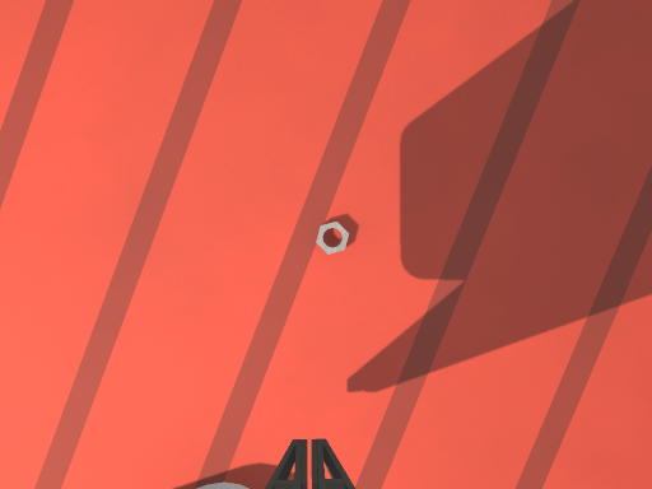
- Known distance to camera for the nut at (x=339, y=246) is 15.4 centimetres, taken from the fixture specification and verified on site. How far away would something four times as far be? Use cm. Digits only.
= 61.6
